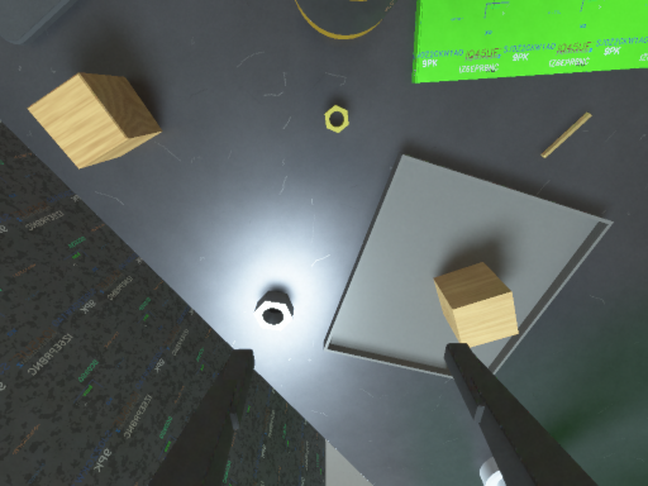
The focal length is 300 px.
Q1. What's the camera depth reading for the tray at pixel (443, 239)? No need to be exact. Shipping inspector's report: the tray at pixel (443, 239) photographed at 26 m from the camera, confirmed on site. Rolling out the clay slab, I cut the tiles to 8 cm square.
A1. 26 m can't be right. It looks like about 26 cm.

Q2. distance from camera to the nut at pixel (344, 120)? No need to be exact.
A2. 21 cm

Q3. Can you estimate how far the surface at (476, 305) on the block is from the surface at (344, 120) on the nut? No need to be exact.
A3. 17 cm

